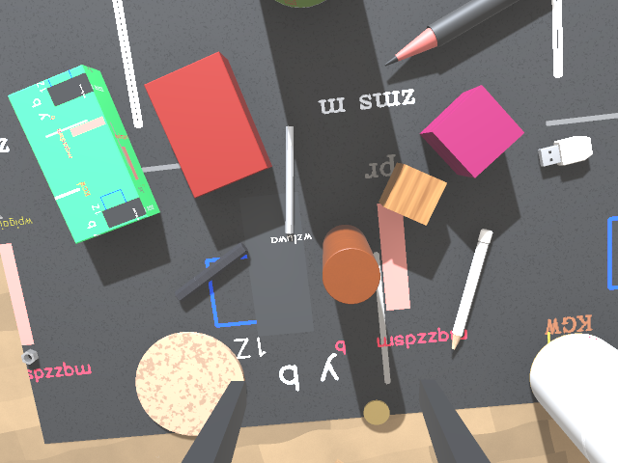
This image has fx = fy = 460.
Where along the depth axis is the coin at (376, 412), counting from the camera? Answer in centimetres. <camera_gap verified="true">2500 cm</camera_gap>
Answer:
That 2500 cm doesn't fit this picture. I'd estimate 35.9 cm.
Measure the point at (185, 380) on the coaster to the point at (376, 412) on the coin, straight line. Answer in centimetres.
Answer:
14.9 cm.
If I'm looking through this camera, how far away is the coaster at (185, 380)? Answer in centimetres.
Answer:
35.8 cm.
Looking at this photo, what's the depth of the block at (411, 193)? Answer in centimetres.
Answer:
30.1 cm.
